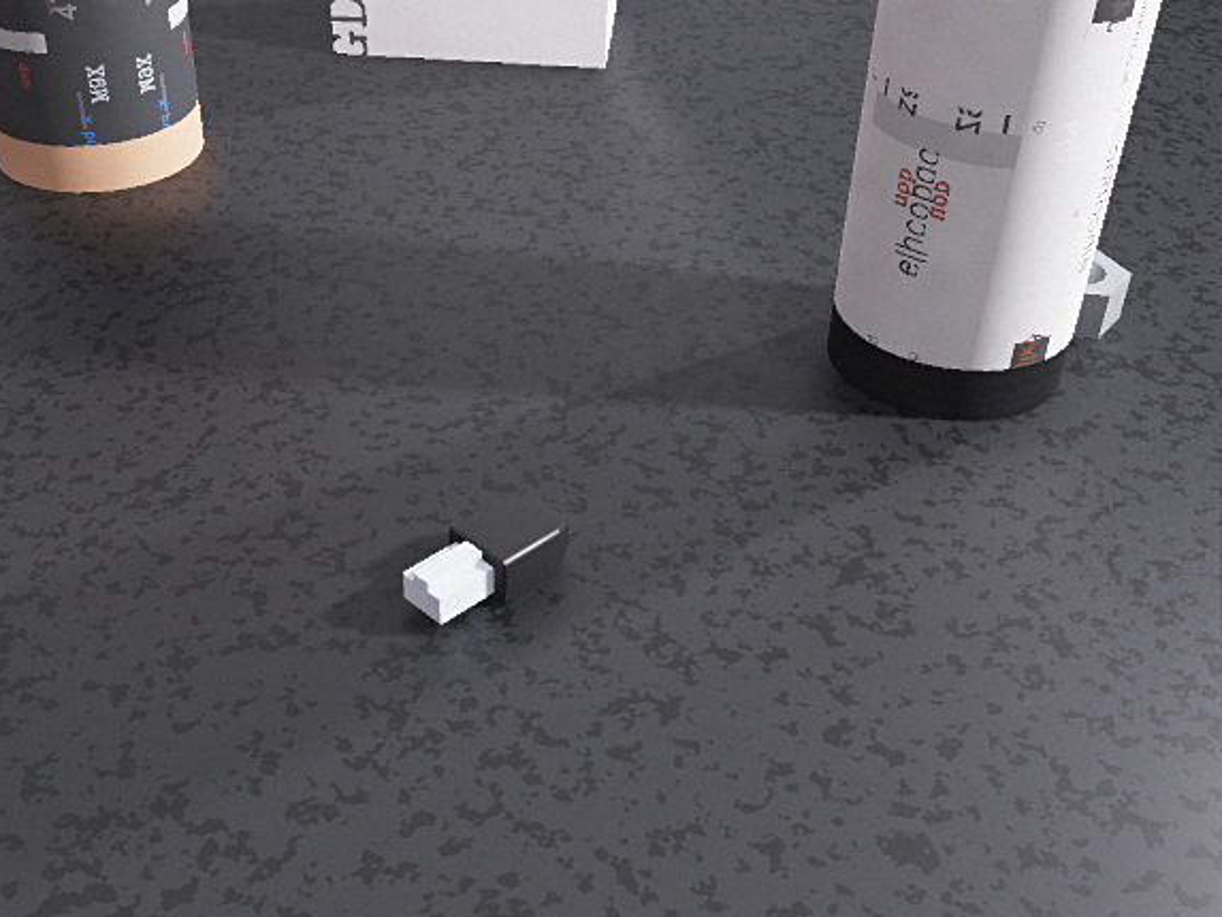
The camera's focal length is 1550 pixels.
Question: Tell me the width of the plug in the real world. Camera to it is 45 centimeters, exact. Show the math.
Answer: Distance from the camera ≈ 45.0 cm (from the question)
Opposite edges: (465, 521), (510, 600)
Apparent size = √((510 − 465)² + (600 − 521)²) = 91 px
True size = distance from the camera × apparent size ÷ focal length = 45.0 × 91 ÷ 1550 = 2.6 cm
